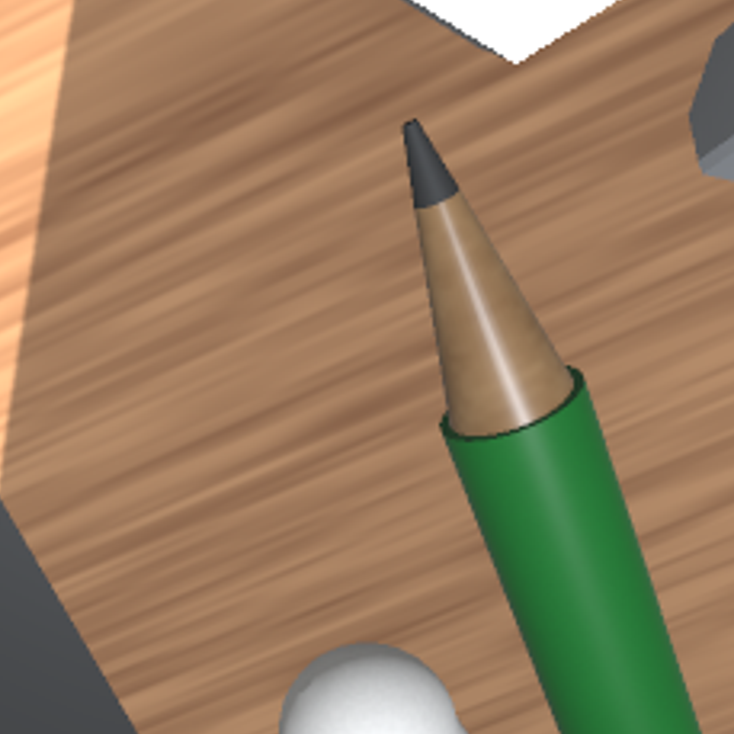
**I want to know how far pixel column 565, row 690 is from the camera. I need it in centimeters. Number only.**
15.8

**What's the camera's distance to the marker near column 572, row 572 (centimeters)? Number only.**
15

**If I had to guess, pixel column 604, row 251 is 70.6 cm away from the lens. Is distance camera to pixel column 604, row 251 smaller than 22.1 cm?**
Yes

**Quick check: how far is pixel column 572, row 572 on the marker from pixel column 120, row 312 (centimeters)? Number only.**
6

